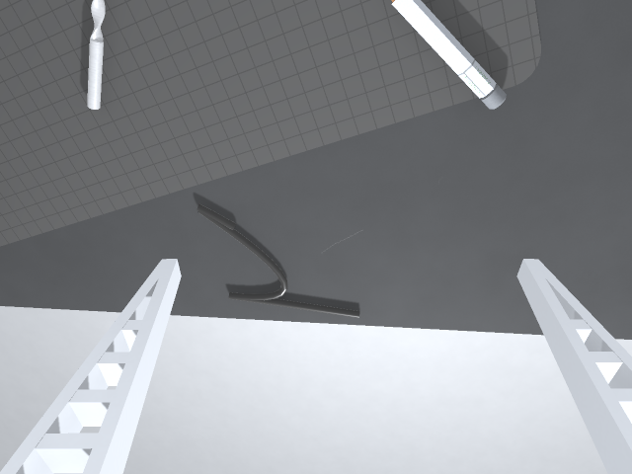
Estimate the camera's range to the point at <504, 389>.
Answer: Somewhere near 150.5 centimeters.
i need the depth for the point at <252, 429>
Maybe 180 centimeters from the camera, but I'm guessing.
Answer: Depth: 176.8 centimeters.
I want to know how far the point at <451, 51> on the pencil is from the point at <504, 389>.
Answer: Just about 149.9 centimeters.
